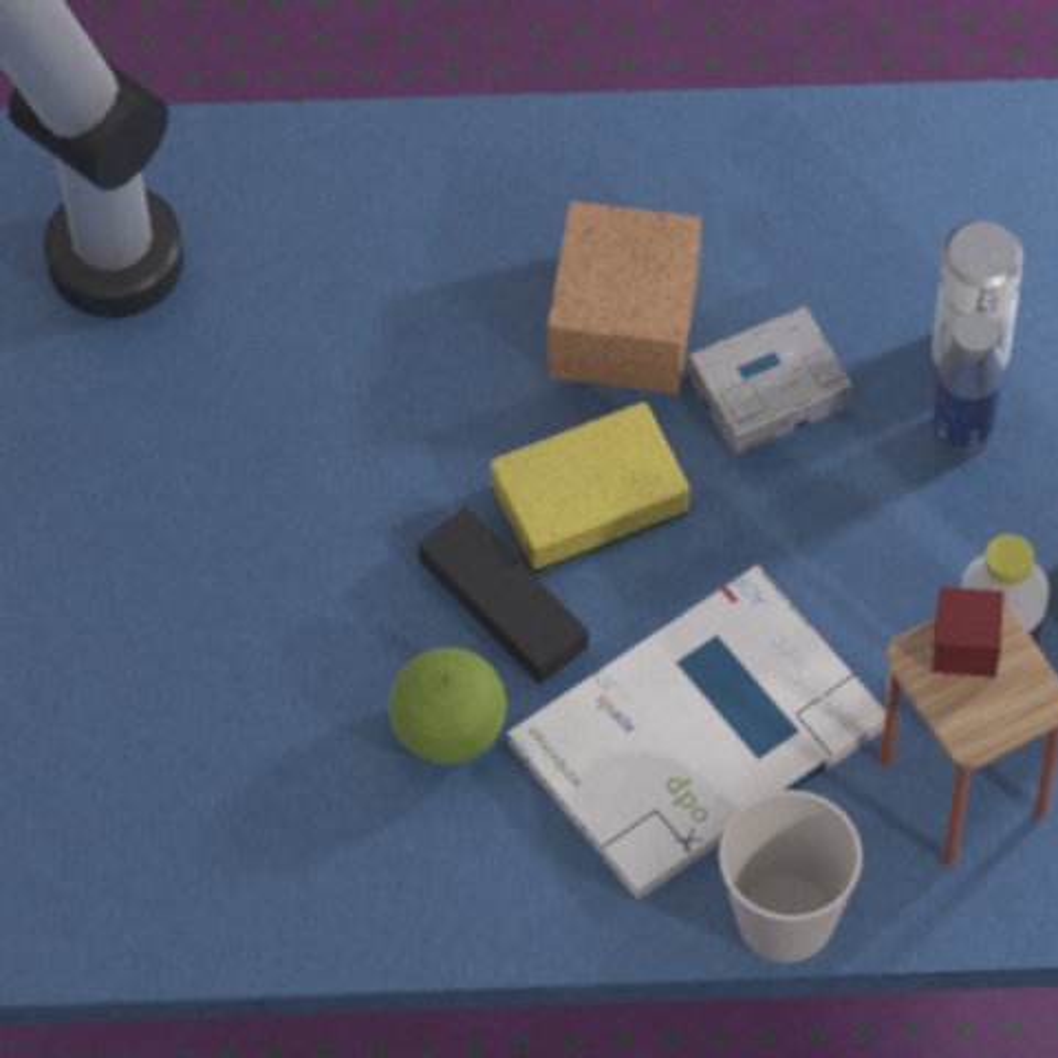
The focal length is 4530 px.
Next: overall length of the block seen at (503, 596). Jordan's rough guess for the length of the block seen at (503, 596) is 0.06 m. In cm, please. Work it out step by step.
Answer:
Depth ≈ 300.6 cm
Endpoints: (436, 527), (569, 663)
Size in pixels = sqrt((569 - 436)^2 + (663 - 527)^2) = 190 px
Real size = depth * size in pixels / focal length = 300.6 * 190 / 4530 = 12.6 cm
